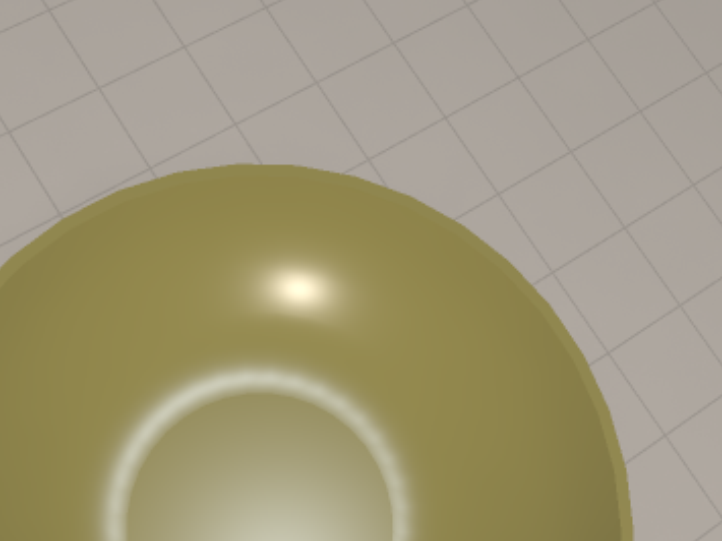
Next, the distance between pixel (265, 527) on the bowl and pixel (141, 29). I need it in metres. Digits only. 0.142
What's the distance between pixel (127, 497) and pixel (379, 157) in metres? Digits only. 0.117
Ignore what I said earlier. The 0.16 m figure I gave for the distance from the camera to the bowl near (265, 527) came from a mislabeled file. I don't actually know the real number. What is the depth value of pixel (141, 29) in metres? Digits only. 0.289
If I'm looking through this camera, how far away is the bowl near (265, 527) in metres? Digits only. 0.248
